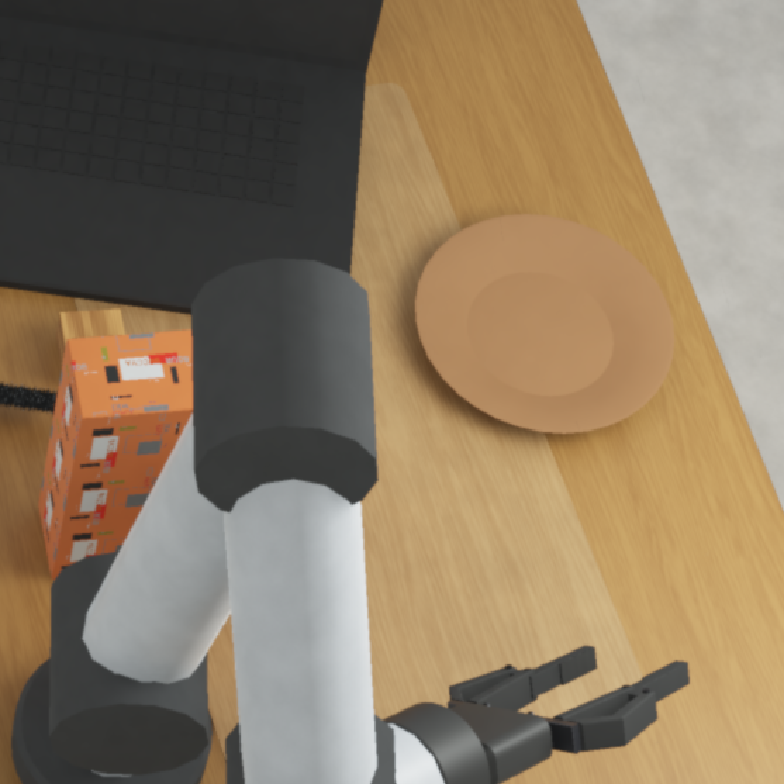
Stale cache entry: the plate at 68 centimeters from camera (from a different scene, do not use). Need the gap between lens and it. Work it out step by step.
Actual size ≈ 18.4 cm
Edges: (421, 278), (667, 368)
Apparent size = √((667 − 421)² + (368 − 278)²) = 262 px
Focal length ≈ 3140 px
Distance = focal length × actual size / apparent size = 3140 × 18.4 / 262 = 220.5 cm
